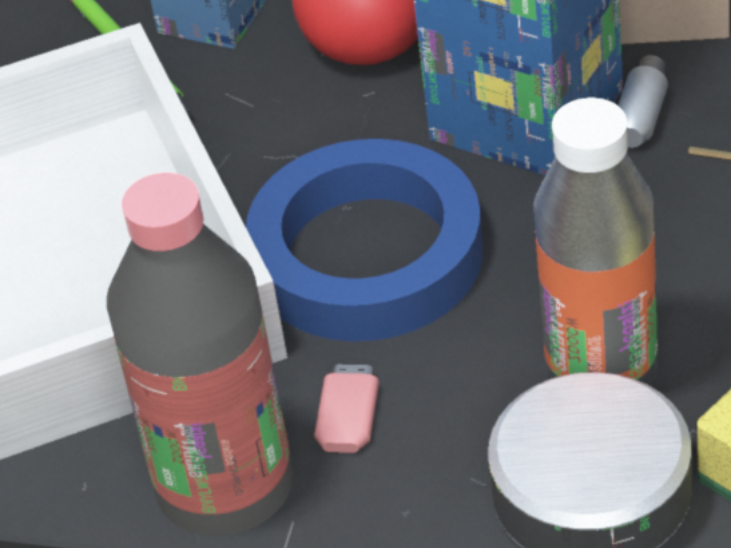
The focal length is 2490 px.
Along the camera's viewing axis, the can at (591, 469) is 1.03 m out.
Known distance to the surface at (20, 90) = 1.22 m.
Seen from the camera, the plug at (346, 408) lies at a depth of 1.1 m.
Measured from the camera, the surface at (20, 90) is 1.22 m away.
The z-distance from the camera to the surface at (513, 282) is 1.15 m.
